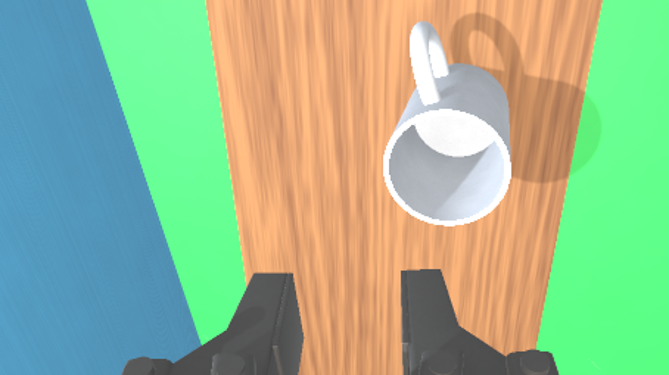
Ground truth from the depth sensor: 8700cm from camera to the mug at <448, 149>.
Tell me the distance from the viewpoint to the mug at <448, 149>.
That 8700cm doesn't fit this picture. I'd estimate 36.3cm.
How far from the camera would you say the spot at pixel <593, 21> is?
30.6cm
